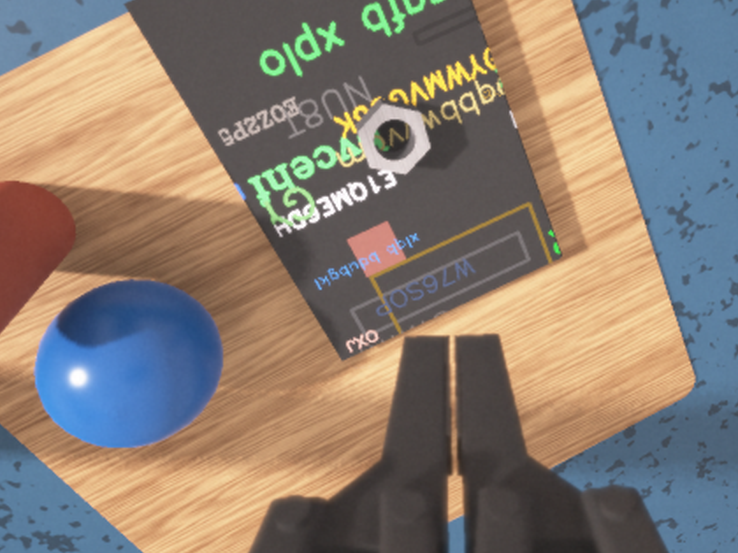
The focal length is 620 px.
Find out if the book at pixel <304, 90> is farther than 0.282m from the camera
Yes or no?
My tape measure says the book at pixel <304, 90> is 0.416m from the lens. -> Yes.
